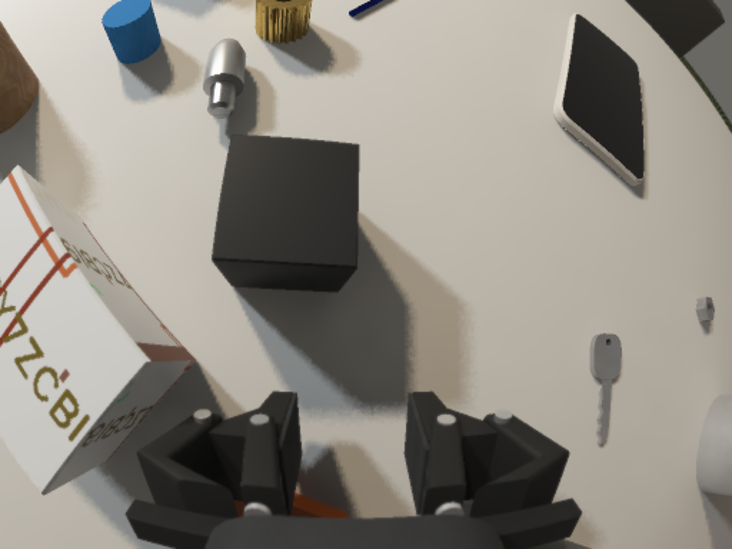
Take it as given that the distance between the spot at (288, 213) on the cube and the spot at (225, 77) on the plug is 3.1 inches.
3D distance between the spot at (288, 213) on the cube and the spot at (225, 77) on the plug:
3.1 inches.
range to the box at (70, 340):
2.6 inches.
